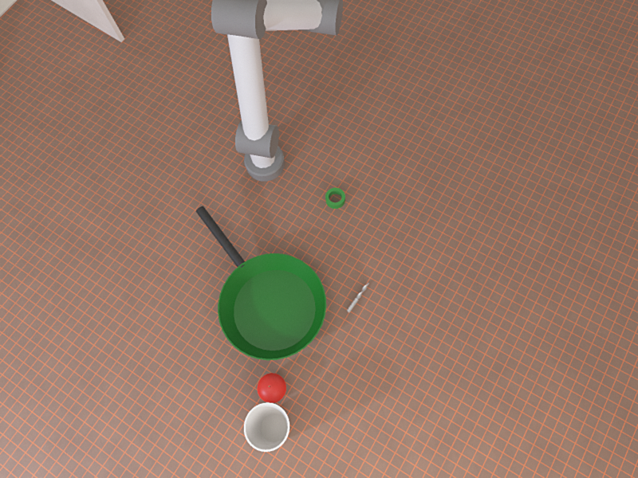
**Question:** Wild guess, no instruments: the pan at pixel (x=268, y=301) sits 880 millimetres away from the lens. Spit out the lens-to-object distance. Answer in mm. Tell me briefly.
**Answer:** About 1181 mm.

